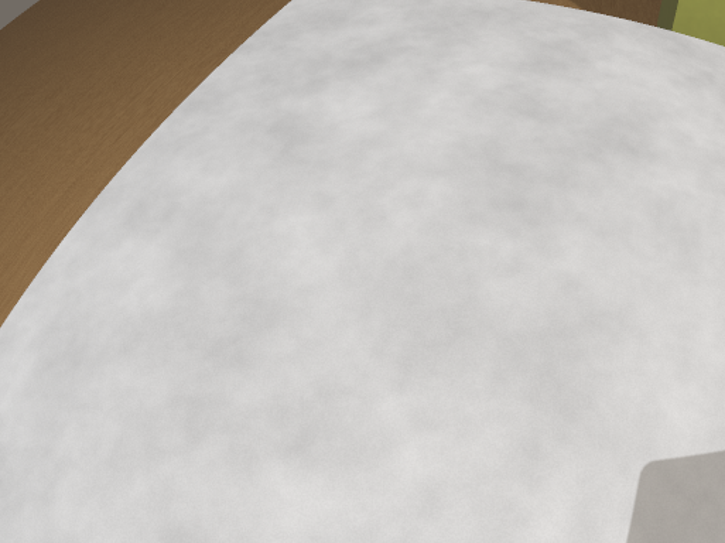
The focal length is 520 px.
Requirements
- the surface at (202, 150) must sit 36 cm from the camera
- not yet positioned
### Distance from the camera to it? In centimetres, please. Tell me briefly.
About 34.4 cm from the camera.

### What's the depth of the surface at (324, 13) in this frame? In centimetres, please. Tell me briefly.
Looks like 45.7 cm.

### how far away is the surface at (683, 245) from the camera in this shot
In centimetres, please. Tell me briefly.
About 24.7 cm from the camera.

